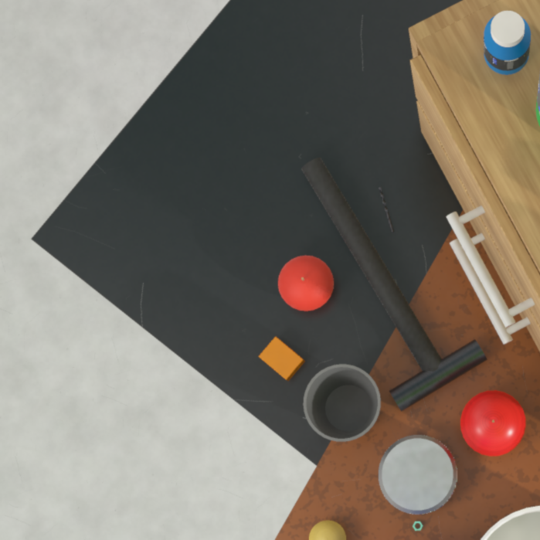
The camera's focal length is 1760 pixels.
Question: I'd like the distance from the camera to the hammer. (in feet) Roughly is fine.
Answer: Depth: 6 feet.

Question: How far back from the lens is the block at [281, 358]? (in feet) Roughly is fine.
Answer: I'd say 6 feet.

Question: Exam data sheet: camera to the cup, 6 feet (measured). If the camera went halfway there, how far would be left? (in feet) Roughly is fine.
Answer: It works out to 3 feet.

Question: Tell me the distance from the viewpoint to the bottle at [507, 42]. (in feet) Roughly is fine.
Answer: The depth is 5 feet.

